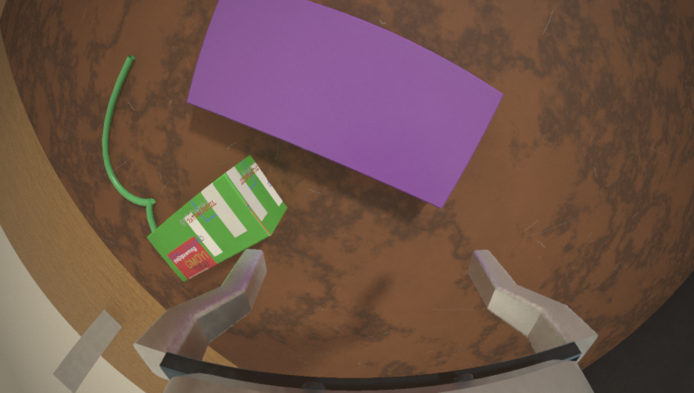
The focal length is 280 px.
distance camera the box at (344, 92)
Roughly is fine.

It's roughly 13 cm from the lens.

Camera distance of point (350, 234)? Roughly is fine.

I'd say 18 cm.

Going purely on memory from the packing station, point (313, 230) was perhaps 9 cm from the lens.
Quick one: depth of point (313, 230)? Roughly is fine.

Roughly 18 cm from the viewpoint.

